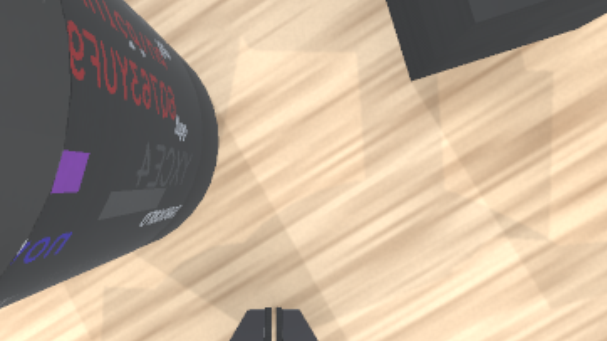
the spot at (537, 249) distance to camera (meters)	0.09
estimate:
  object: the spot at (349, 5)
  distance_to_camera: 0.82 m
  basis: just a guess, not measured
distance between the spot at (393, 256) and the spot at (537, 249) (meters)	0.03
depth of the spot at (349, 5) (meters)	0.09
